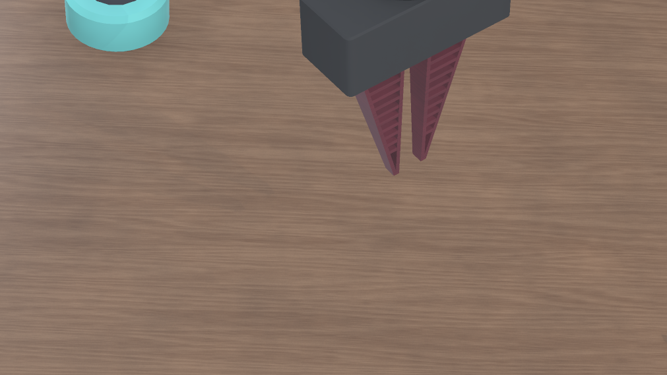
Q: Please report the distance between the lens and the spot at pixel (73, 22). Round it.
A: 121 cm
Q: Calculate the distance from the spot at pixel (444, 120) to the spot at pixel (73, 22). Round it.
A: 28 cm
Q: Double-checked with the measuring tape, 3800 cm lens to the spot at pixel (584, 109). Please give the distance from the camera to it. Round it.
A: About 121 cm, going by the photo. Is 3800 cm a typo?
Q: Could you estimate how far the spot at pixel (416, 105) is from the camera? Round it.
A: 100 cm
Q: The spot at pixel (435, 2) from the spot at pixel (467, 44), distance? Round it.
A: 34 cm
